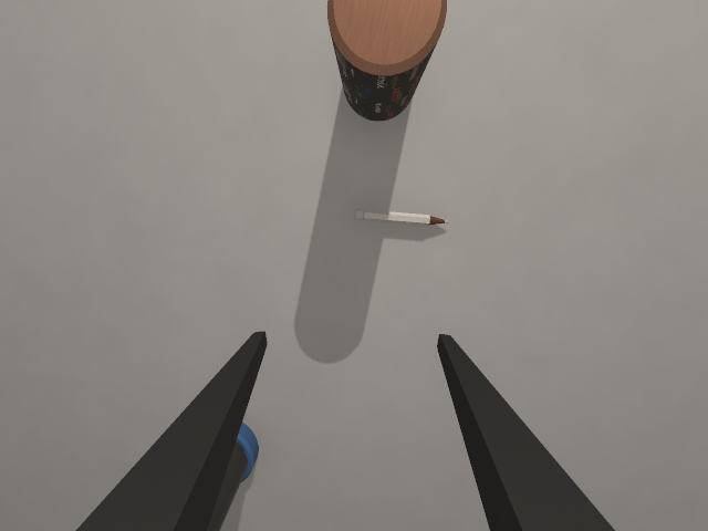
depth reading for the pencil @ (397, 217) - 30.2 cm
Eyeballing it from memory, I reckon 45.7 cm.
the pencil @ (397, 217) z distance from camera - 30.2 cm
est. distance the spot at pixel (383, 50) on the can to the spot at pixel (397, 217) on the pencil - 15.1 cm
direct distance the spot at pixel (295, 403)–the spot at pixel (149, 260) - 22.9 cm
